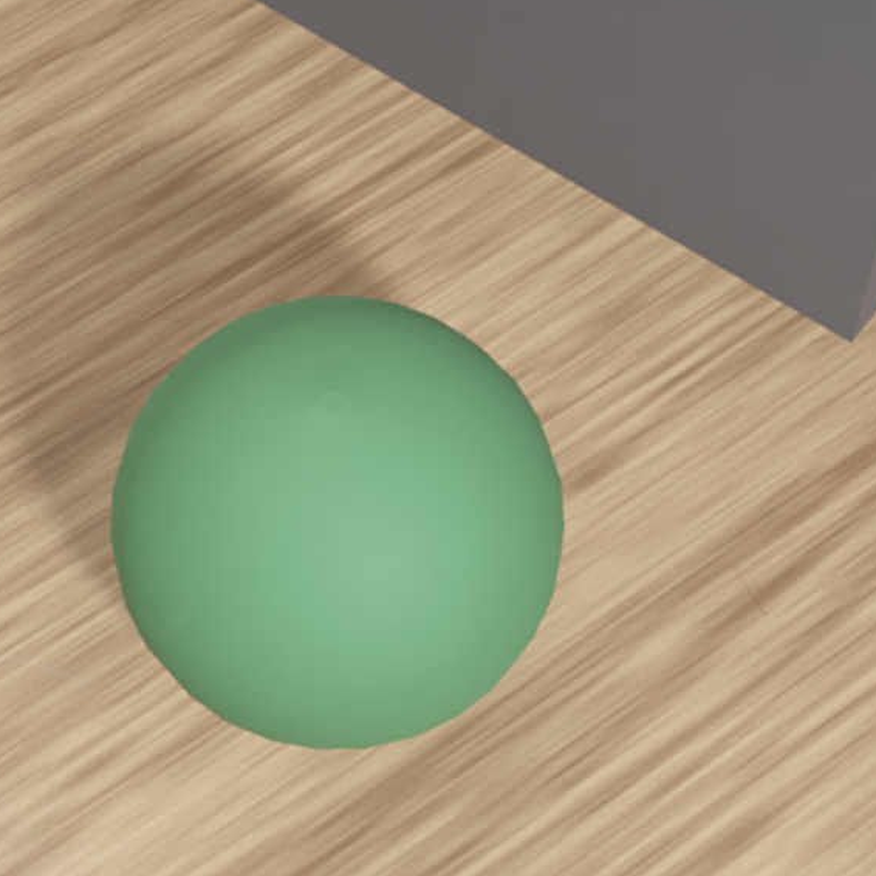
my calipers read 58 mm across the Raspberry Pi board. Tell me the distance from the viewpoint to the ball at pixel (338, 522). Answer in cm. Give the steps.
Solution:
Physical size ≈ 5.5 cm
Endpoints: (110, 522), (564, 522)
Apparent size = 564 − 110 = 454 px
Focal length ≈ 2510 px
Distance from the camera = focal length × physical size / apparent size = 2510 × 5.5 / 454 = 30.4 cm
